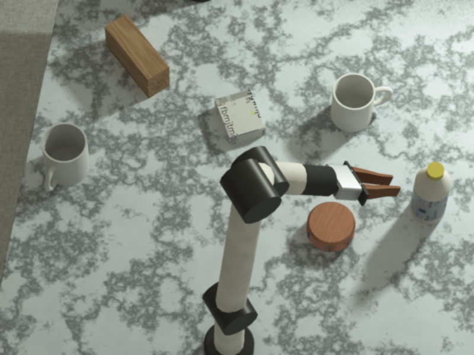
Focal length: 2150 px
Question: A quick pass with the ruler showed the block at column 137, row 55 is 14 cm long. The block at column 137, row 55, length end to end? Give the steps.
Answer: Physical size: about 14.0 cm, as given
Answer: 14.0 cm
